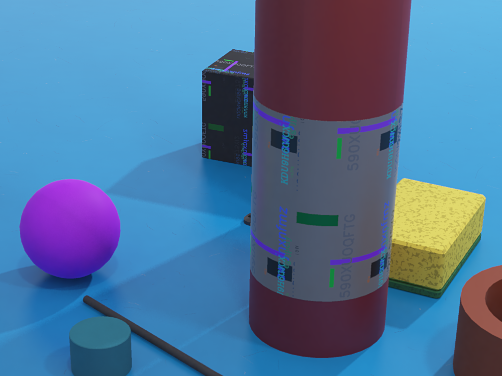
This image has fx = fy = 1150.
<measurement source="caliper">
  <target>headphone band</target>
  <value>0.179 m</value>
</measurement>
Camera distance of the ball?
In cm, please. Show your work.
True size ≈ 6.5 cm
Endpoints: (19, 228), (120, 228)
Size in pixels = 120 - 19 = 101 px
Depth = focal length * true size / size in pixels = 1150 * 6.5 / 101 = 74.0 cm
